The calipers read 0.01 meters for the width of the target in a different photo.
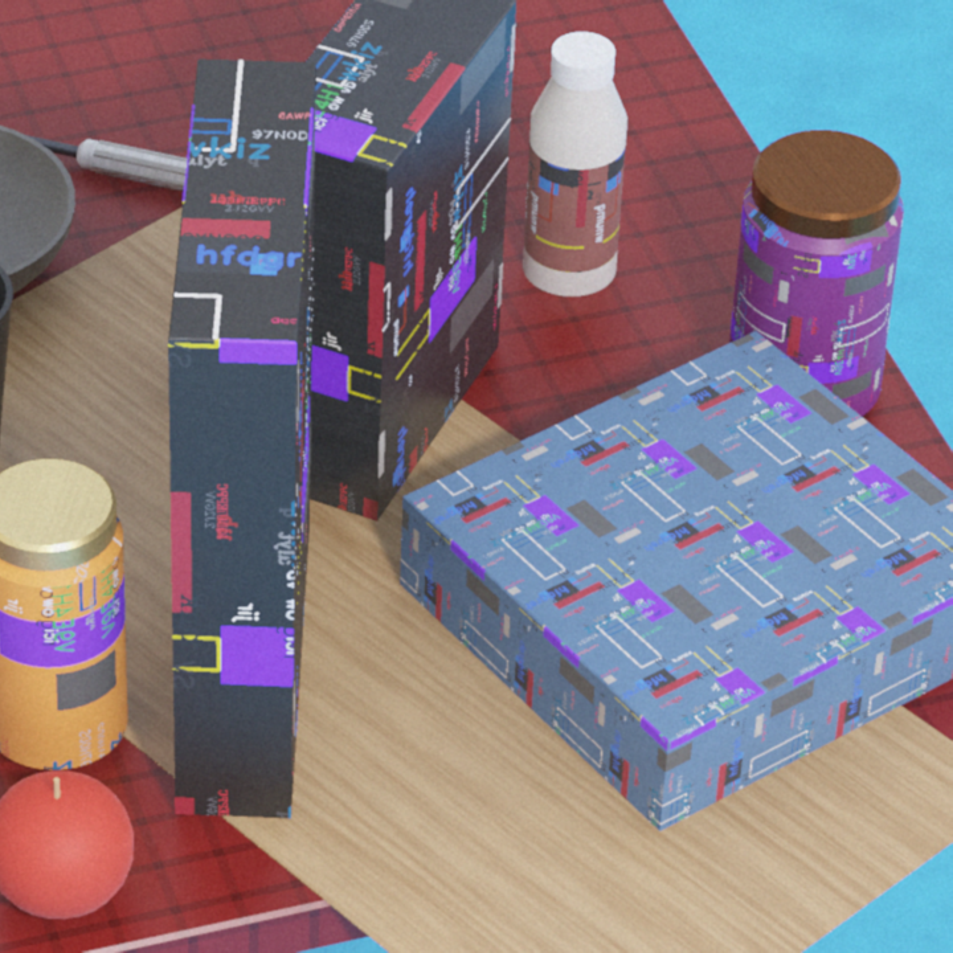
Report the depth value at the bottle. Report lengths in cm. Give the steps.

True size ≈ 4.6 cm
Opposite edges: (528, 161), (622, 167)
Size in pixels = √((622 − 528)² + (167 − 161)²) = 94 px
Focal length ≈ 4250 px
Depth = focal length × true size ÷ size in pixels = 4250 × 4.6 ÷ 94 = 208.0 cm
